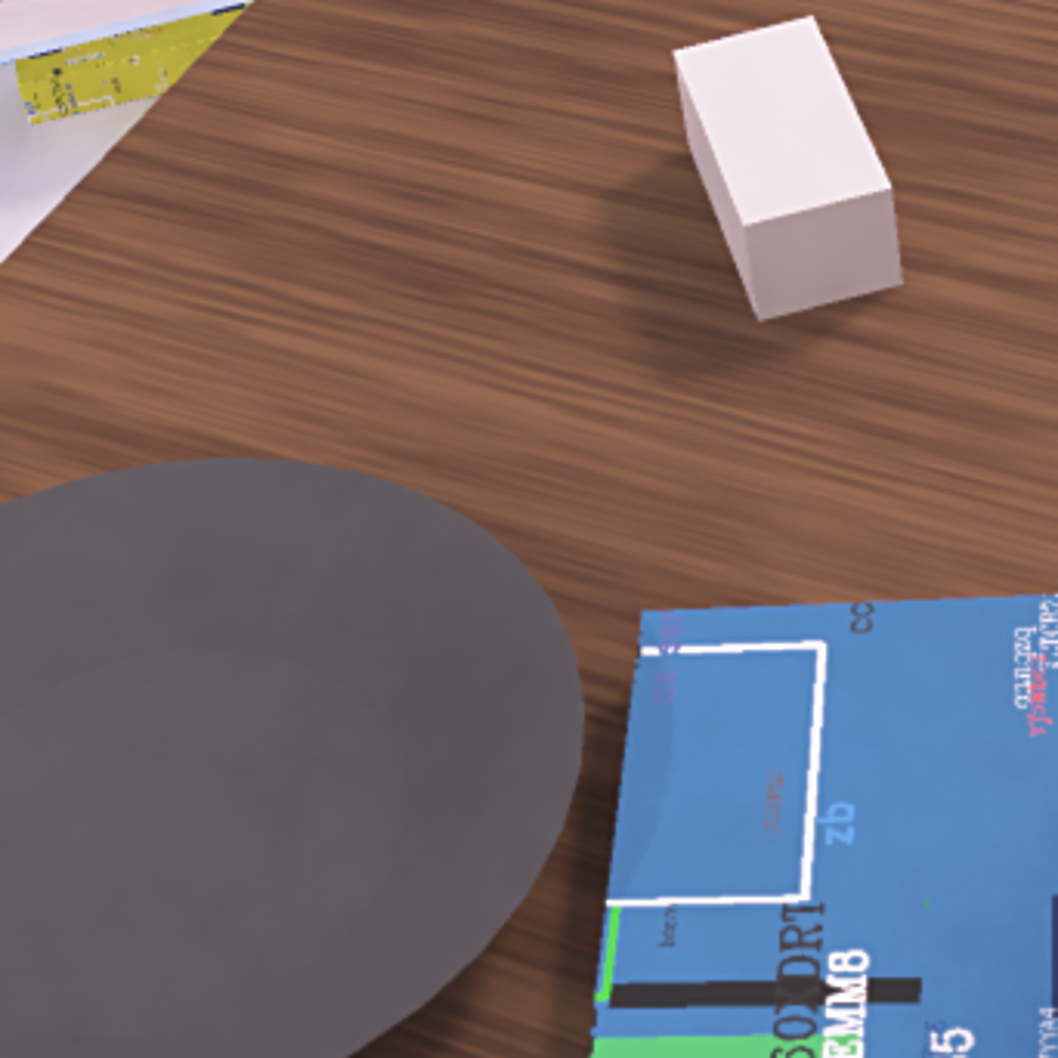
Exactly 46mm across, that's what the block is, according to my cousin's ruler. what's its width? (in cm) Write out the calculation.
True span ≈ 4.6 cm (your figure)
Answer: 4.6 cm
